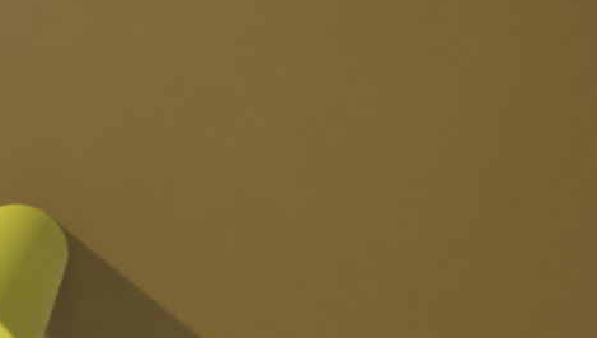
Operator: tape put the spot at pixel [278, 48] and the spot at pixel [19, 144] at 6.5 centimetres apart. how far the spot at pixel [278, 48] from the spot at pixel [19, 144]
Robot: 6.5 centimetres
